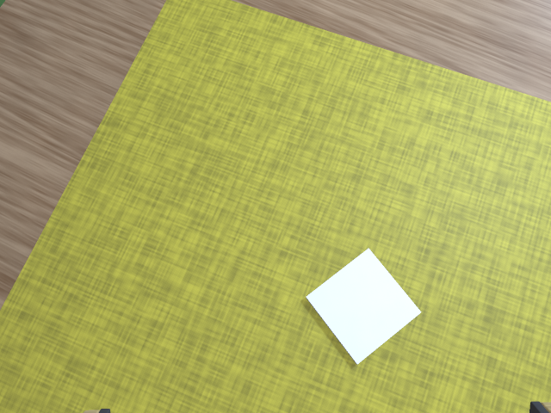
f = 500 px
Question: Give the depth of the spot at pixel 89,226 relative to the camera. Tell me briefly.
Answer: Approximately 0.413m.

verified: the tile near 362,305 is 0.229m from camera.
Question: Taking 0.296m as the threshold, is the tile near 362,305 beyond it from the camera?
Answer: No

